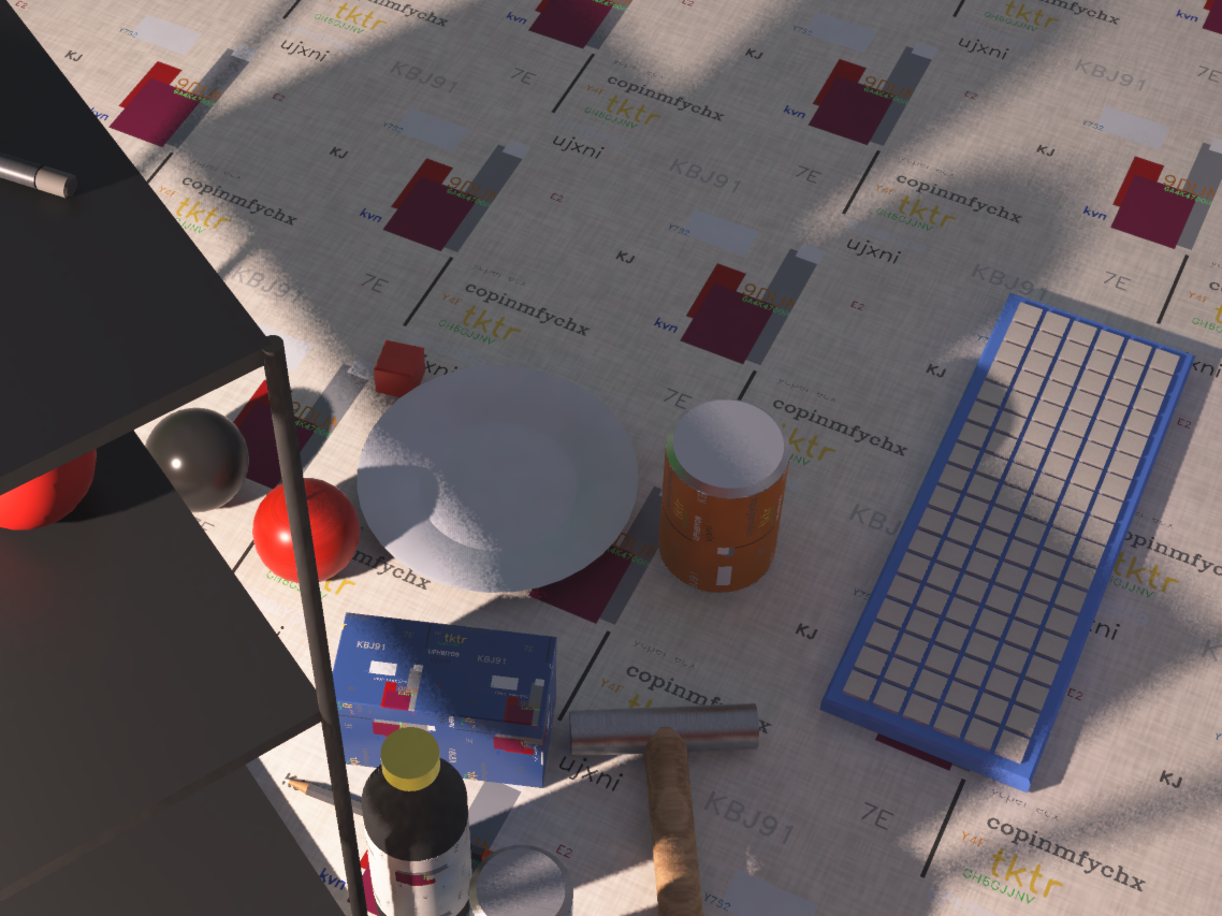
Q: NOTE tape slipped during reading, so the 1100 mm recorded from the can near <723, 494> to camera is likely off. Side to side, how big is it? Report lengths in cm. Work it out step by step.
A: Distance ≈ 130.0 cm
Endpoints: (663, 490), (782, 502)
Size in the image = √((782 − 663)² + (502 − 490)²) = 120 px
Focal length ≈ 2180 px
Actual size = distance × size in the image ÷ focal length = 130.0 × 120 ÷ 2180 = 7.2 cm
